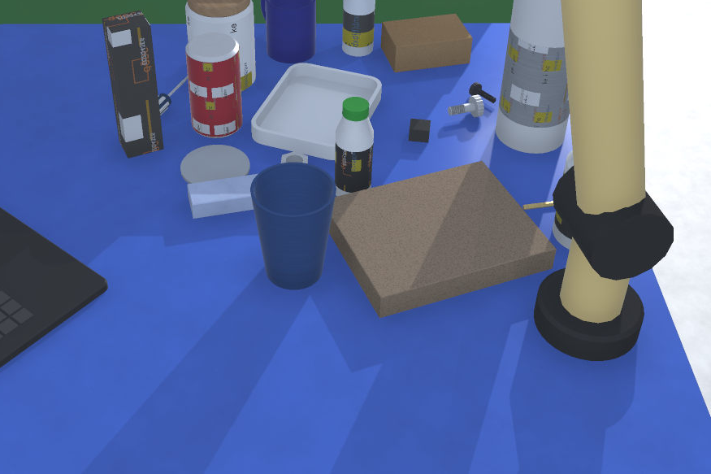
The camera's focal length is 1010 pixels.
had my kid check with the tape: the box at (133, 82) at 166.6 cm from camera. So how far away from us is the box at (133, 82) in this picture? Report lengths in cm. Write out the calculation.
Depth ≈ 166.6 cm (as stated)
No estimate is needed, so the answer is 166.6 cm.
